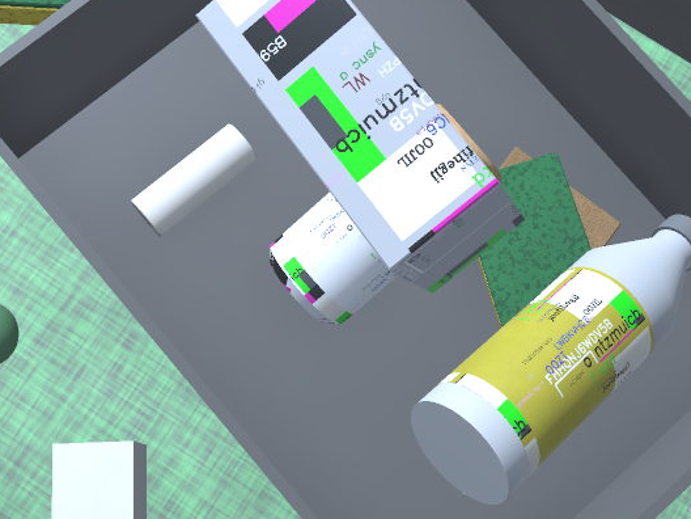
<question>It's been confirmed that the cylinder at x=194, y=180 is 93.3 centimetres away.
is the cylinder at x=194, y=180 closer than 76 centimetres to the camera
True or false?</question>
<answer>False</answer>
